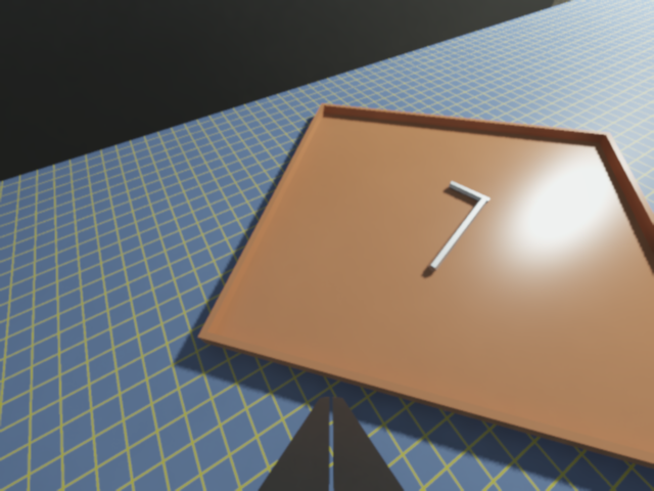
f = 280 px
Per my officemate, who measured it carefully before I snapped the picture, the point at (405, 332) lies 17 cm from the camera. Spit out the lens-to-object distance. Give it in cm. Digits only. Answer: 17
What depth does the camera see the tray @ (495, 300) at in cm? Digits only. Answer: 18
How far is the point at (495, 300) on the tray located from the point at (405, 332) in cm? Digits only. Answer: 6.3
